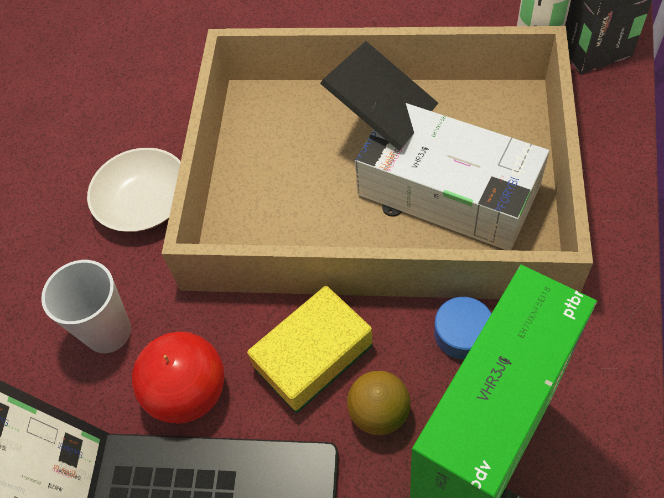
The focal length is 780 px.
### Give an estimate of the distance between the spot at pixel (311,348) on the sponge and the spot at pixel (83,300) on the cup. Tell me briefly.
Looks like 235 mm.

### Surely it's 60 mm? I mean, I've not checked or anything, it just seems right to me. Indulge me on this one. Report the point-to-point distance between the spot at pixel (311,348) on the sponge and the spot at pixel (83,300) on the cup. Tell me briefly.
~235 mm

